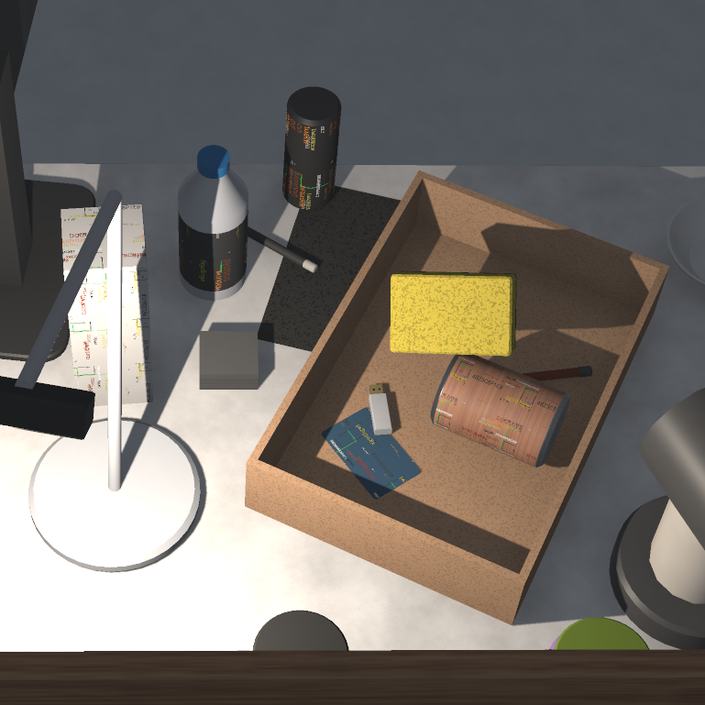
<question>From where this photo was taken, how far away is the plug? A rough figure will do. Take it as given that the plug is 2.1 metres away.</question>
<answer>2.1 metres</answer>
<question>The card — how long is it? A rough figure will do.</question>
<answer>0.1 metres</answer>
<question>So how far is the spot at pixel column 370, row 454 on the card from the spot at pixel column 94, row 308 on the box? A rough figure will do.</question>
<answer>0.4 metres</answer>
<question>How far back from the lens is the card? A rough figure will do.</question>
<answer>2.1 metres</answer>
